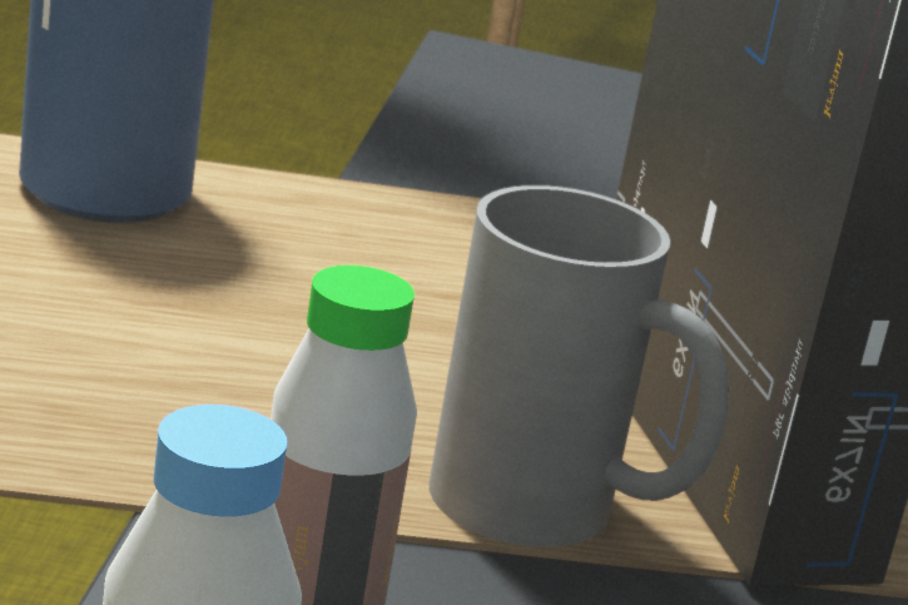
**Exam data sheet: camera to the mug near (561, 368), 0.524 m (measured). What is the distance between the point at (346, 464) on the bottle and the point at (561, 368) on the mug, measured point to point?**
I get 0.087 m.

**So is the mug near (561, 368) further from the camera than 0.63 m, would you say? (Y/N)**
N

